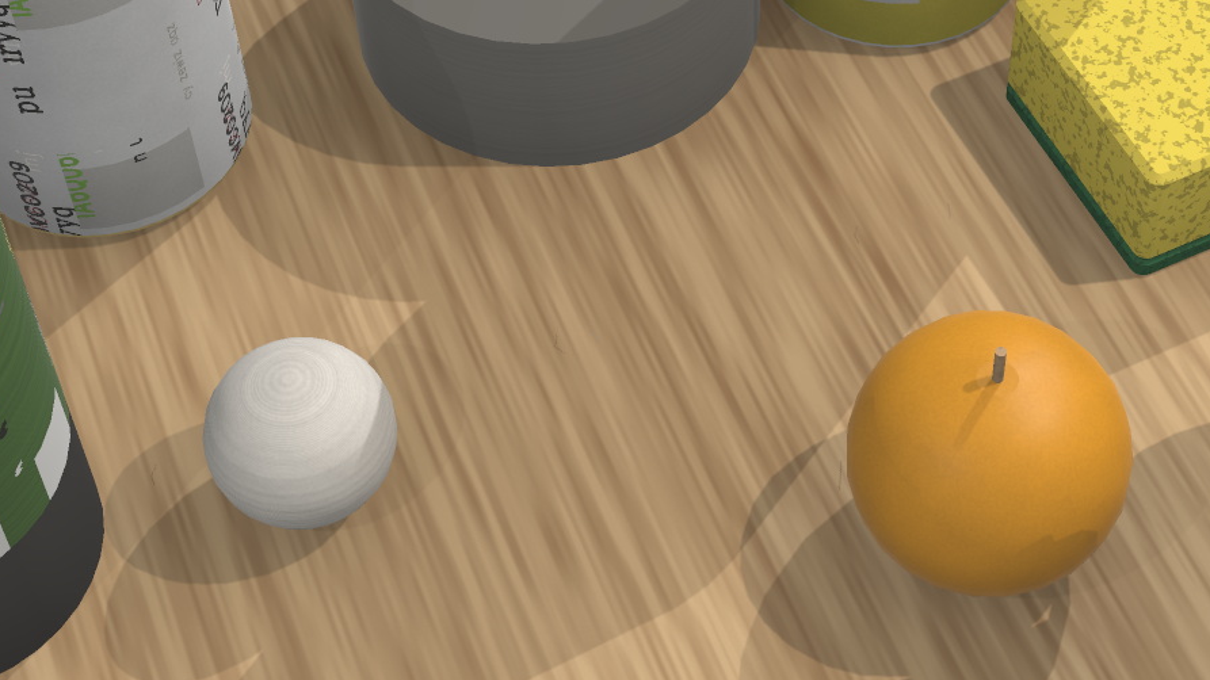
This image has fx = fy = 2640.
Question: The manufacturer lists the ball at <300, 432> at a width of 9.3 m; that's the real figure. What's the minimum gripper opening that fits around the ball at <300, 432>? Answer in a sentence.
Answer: It looks closer to 0.043 m, so I'd double-check that 9.3 m.

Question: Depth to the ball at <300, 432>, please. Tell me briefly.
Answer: Close to 0.584 m.

